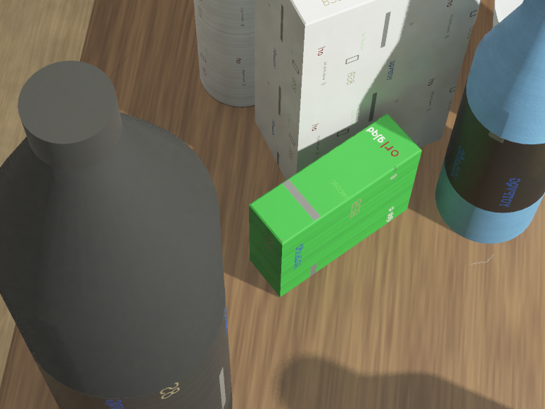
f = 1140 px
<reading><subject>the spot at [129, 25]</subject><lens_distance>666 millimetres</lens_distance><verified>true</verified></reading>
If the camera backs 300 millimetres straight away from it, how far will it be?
966 millimetres

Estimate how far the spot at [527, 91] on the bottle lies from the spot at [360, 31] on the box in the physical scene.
76 millimetres

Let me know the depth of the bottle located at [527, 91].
485 millimetres

